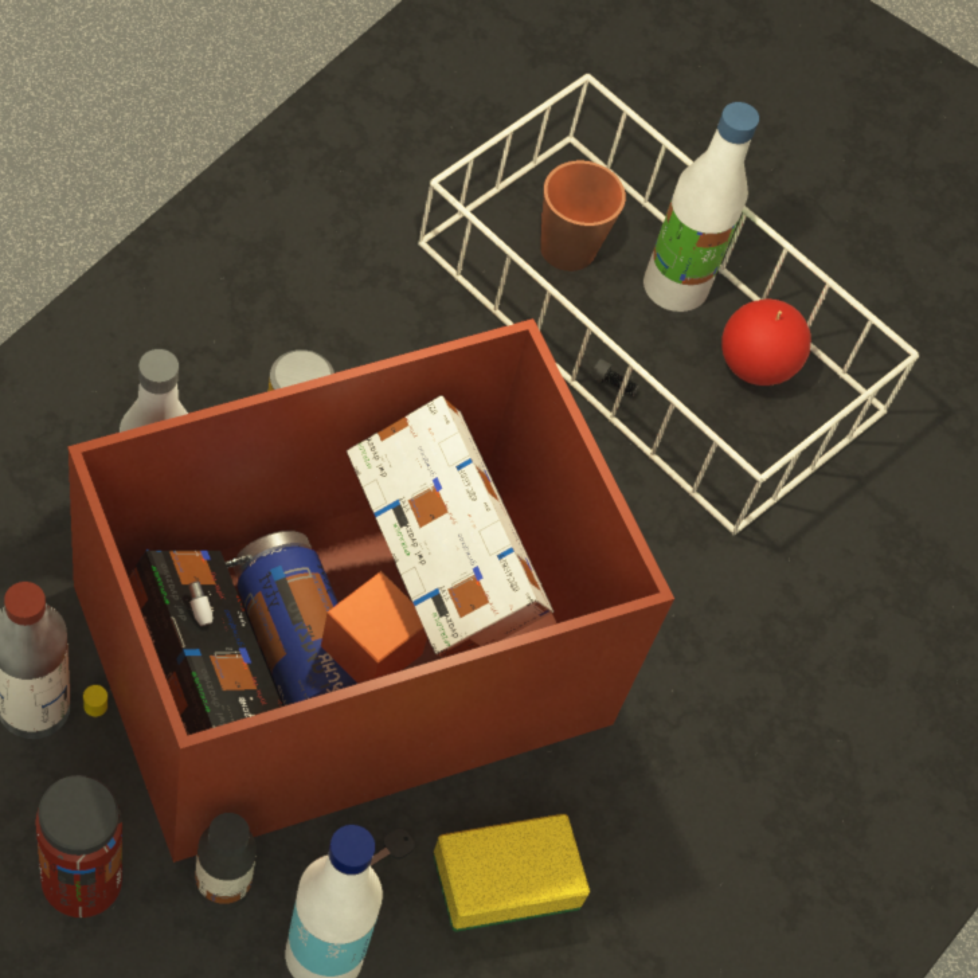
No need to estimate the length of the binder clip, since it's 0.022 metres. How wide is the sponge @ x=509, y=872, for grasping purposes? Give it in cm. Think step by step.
Depth: about 165.2 cm
Edge pixels: (502, 823), (519, 919)
Size in pixels = sqrt((519 - 502)^2 + (919 - 823)^2) = 97 px
Focal length: about 2140 px
Physical size = depth * size in pixels / focal length = 165.2 * 97 / 2140 = 7.5 cm
